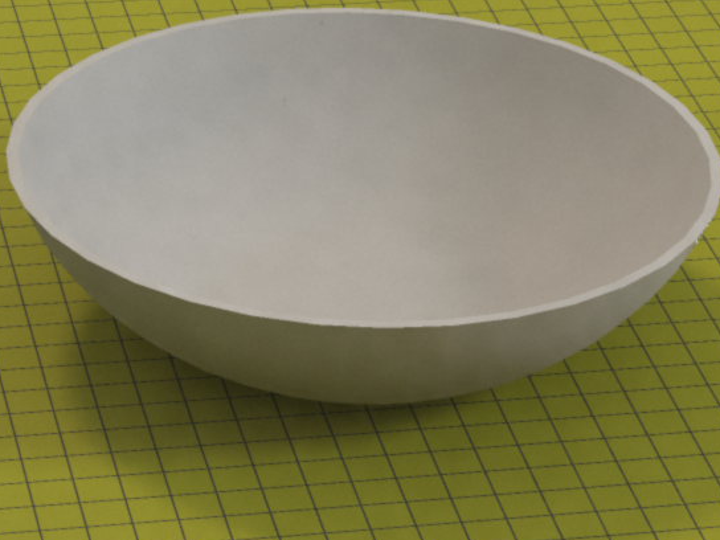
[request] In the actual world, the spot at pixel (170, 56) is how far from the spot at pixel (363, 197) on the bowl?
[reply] roughly 0.065 metres
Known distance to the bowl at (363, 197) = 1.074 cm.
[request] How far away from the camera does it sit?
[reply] It looks closer to 1.074 metres, so I'd double-check that 1.074 cm.
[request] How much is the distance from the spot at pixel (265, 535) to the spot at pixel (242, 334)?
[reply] roughly 0.048 metres
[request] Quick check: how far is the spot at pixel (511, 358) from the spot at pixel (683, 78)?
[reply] roughly 0.24 metres
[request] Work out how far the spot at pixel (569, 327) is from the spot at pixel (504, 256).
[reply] roughly 0.107 metres
